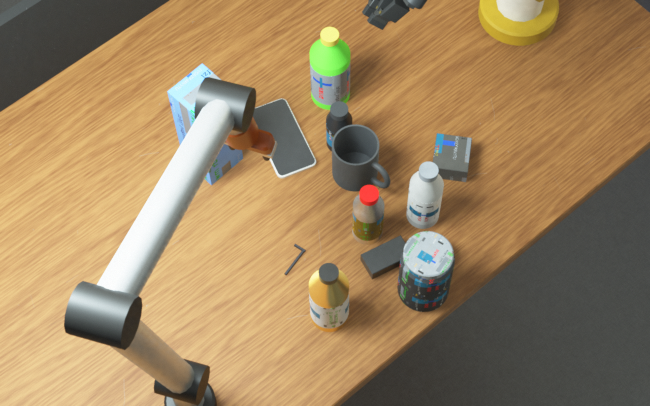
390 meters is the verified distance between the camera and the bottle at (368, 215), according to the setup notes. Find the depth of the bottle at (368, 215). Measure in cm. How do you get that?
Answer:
390 meters can't be right, so I'll go by the picture.
True span ≈ 4.8 cm
Opposite edges: (352, 214), (383, 214)
Span in pixels = 383 - 352 = 31 px
Focal length ≈ 1170 px
Distance from the camera = focal length · true span / span in pixels = 1170 · 4.8 / 31 = 181.2 cm
